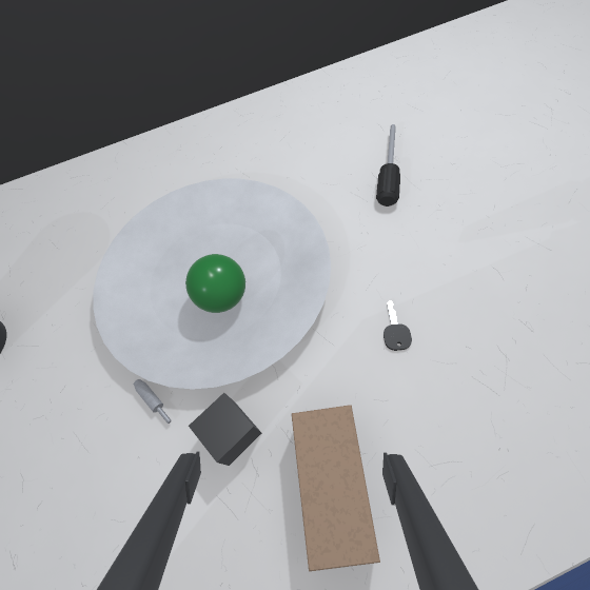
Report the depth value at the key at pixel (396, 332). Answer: The camera is 36.3 cm from the key at pixel (396, 332).
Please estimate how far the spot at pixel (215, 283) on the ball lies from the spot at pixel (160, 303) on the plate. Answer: 9.1 cm or so.
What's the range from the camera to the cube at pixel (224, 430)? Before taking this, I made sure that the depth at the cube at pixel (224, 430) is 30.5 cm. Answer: 30.5 cm from the camera.
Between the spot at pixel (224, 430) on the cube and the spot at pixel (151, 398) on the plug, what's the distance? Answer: I get 8.9 cm.
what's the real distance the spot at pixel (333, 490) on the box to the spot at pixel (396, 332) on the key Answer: I get 15.3 cm.
